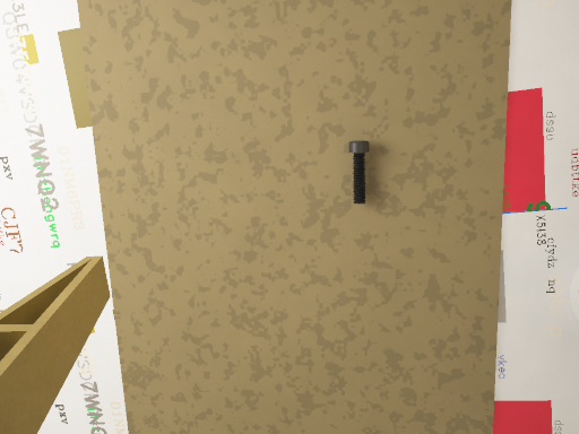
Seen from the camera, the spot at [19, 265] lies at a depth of 15 inches.
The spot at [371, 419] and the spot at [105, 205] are 10 inches apart.
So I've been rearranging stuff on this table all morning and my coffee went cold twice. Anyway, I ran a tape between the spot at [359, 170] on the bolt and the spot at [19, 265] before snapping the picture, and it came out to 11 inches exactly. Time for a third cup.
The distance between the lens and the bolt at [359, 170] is 13 inches.
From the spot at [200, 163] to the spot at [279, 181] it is 2 inches.
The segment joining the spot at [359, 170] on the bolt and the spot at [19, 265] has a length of 11 inches.
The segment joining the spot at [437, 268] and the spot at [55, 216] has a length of 11 inches.
